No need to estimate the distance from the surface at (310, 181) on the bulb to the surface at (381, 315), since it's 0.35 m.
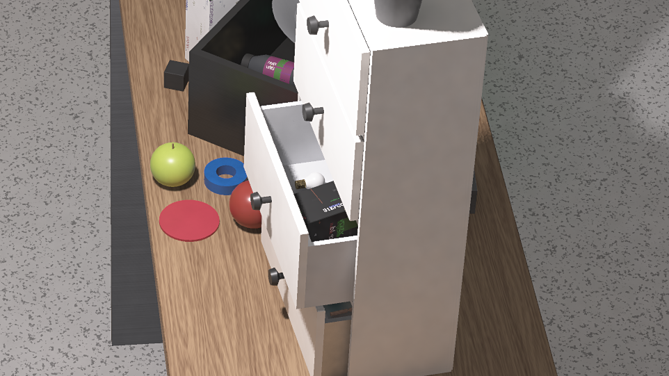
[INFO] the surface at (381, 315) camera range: 5.57 m
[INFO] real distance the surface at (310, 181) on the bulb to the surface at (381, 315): 0.35 m
